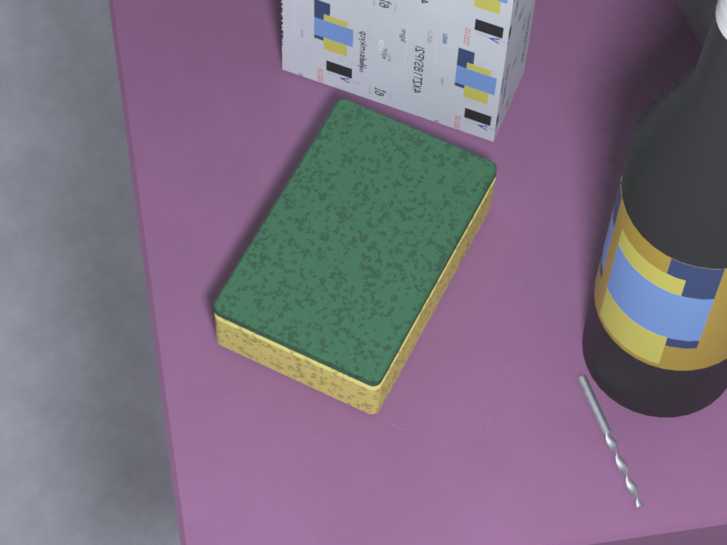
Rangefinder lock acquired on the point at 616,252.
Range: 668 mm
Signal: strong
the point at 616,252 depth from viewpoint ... 668 mm
